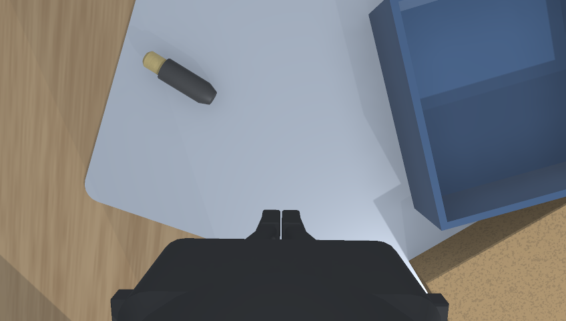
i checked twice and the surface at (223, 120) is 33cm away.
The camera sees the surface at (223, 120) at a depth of 33cm.
